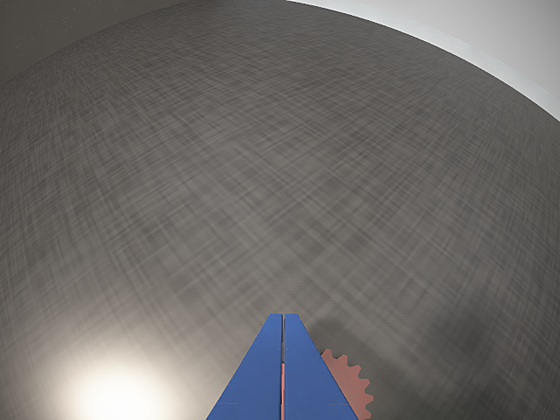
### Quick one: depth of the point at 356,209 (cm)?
18.9 centimetres

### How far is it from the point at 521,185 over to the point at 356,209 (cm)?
20.1 centimetres

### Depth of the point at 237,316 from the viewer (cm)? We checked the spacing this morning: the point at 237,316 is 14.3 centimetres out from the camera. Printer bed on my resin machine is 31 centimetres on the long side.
14.3 centimetres

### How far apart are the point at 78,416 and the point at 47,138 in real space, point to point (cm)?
31.1 centimetres

